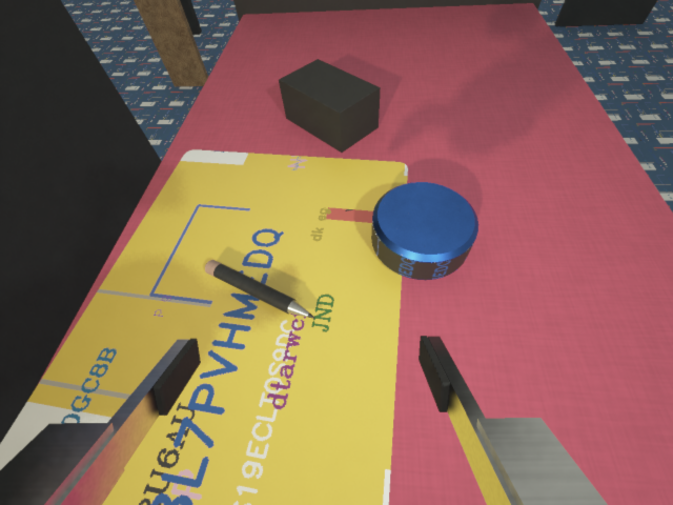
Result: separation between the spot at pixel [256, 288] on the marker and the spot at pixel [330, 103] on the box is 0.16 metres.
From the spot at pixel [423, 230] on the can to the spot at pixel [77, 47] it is 0.643 metres.
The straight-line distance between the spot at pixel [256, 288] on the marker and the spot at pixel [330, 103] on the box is 0.16 metres.
